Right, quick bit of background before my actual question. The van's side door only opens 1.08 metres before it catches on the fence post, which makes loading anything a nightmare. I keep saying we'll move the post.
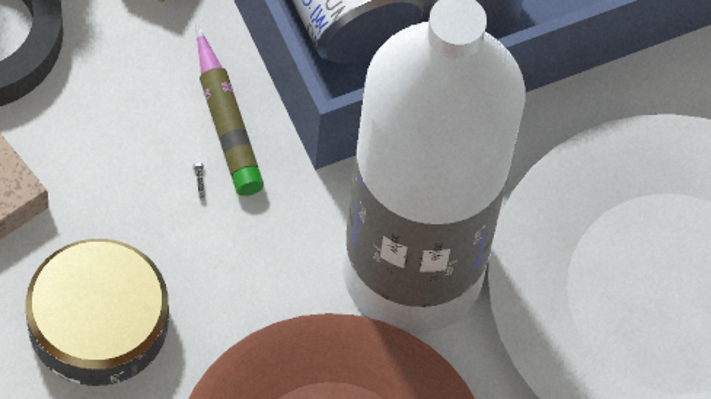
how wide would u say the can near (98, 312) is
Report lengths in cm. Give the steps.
Distance ≈ 165.6 cm
Edges: (26, 312), (168, 312)
Apparent span = 168 − 26 = 142 px
Focal length ≈ 2780 px
Physical span = distance × apparent span / focal length = 165.6 × 142 / 2780 = 8.5 cm
